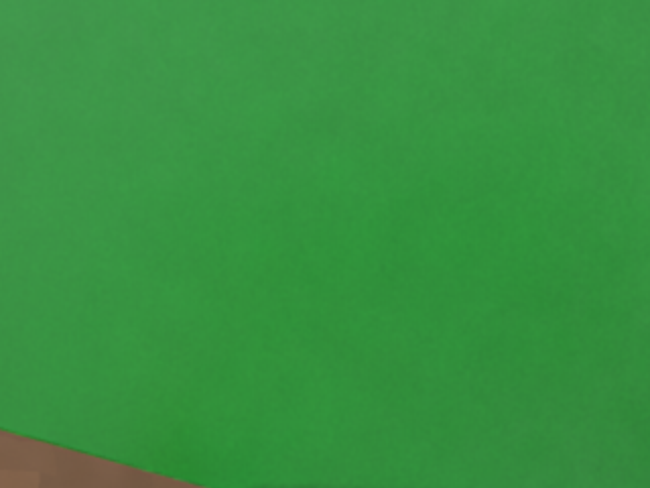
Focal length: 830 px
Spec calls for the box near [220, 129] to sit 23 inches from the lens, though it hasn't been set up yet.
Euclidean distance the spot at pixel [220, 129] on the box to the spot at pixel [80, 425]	2 inches
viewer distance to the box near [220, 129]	4 inches
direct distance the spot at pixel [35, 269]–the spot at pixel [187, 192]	1 inch
